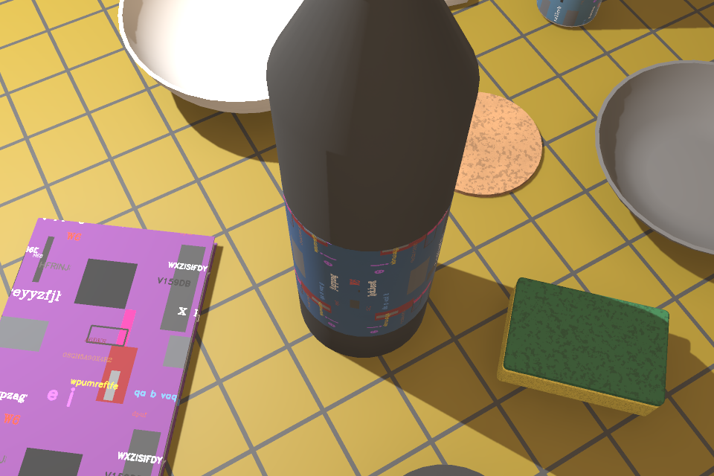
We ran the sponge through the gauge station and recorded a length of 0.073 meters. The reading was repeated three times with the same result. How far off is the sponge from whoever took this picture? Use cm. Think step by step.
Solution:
Real size ~ 7.3 cm (your figure)
Edges: (504, 328), (665, 365)
Size in pixels = sqrt((665 - 504)**2 + (365 - 328)**2) = 165 px
Focal length ~ 730 px
Depth = focal length * real size / size in pixels = 730 * 7.3 / 165 = 32.3 cm
